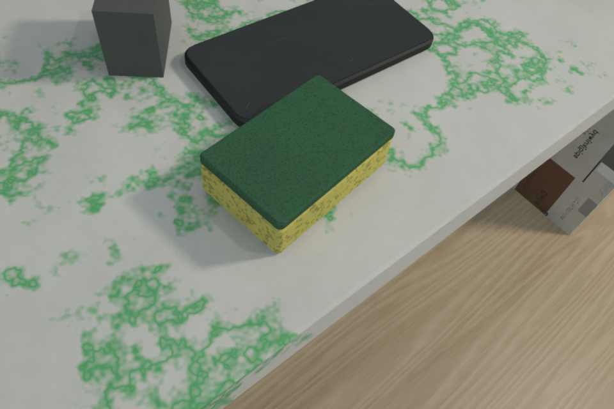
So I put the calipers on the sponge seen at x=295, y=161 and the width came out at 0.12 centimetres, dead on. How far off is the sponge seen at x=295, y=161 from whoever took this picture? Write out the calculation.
0.12 centimetres can't be right, so I'll go by the picture.
True size ≈ 6.2 cm
Opposite edges: (259, 113), (337, 203)
Apparent size = √((337 − 259)² + (203 − 113)²) = 119 px
Focal length ≈ 540 px
Depth = focal length × true size / apparent size = 540 × 6.2 / 119 = 28.1 cm
